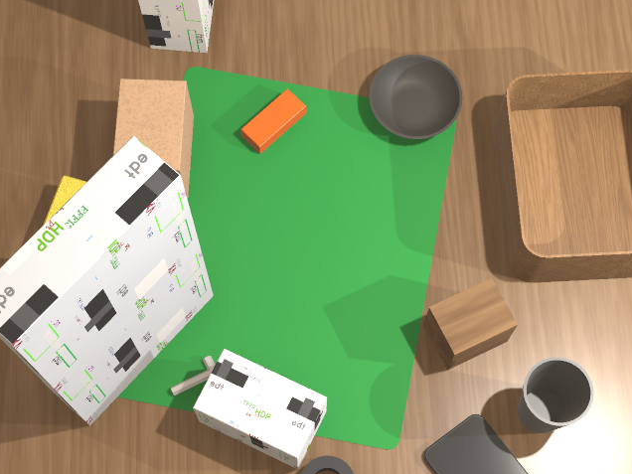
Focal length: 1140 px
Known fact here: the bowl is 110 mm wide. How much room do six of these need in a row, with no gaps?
660 mm

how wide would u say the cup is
80 mm

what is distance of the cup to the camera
1294 mm

